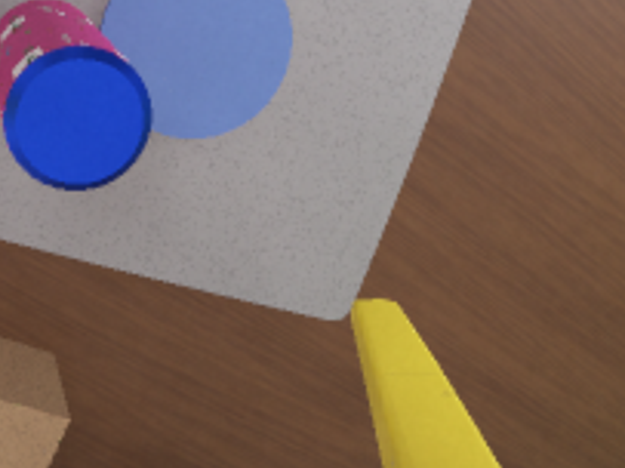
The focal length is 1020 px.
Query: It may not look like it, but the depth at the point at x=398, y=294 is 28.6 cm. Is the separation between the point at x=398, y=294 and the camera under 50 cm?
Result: Yes
